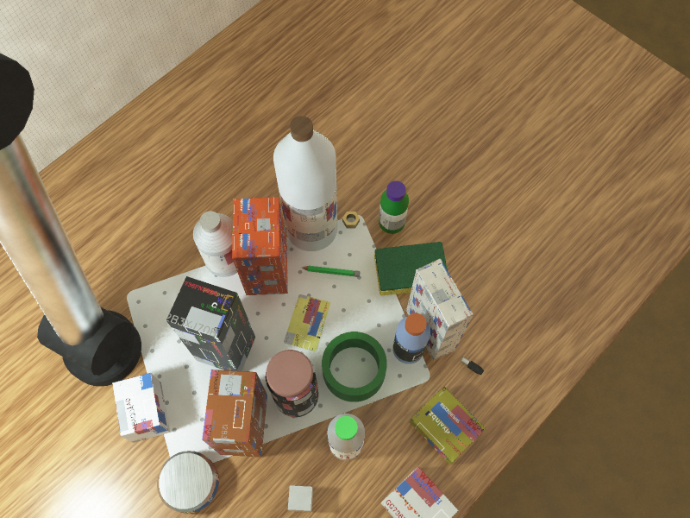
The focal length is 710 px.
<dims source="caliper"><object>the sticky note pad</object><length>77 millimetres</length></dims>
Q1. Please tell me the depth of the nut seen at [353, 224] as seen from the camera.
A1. 1201 millimetres

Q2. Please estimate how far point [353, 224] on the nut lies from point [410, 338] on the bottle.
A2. 262 millimetres

